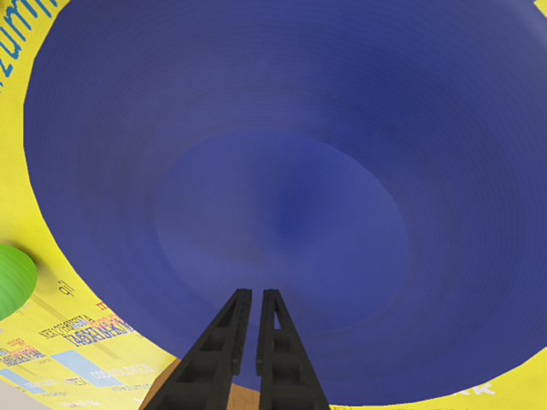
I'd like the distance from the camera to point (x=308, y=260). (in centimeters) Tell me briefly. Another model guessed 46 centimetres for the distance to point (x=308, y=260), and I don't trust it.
About 11.5 centimetres from the camera.
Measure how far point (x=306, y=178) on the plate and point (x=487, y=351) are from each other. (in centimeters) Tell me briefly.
The distance is about 10.7 centimetres.
